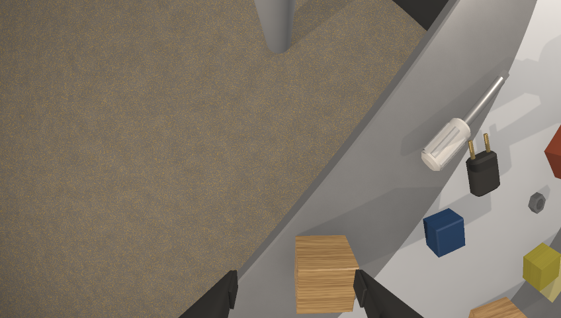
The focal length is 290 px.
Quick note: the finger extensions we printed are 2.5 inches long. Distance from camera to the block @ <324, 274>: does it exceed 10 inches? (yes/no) No.
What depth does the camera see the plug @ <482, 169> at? About 8.3 inches.
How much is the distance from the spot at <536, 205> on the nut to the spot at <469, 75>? About 6.8 inches.
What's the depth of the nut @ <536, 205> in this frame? About 9.2 inches.
